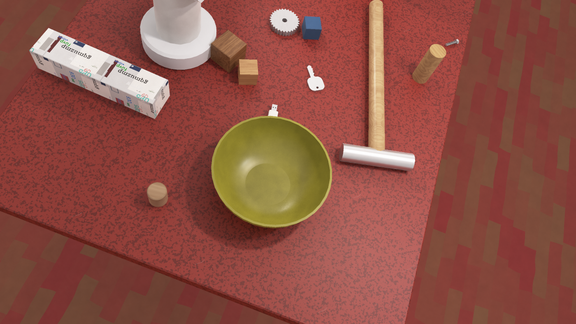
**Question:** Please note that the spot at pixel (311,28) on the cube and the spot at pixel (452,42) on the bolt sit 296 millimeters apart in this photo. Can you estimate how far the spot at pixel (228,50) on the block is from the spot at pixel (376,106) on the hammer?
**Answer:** approx. 275 millimeters

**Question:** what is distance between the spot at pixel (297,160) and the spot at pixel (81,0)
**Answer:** approx. 1604 millimeters

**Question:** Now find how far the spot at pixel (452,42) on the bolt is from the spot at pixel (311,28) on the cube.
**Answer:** 296 millimeters

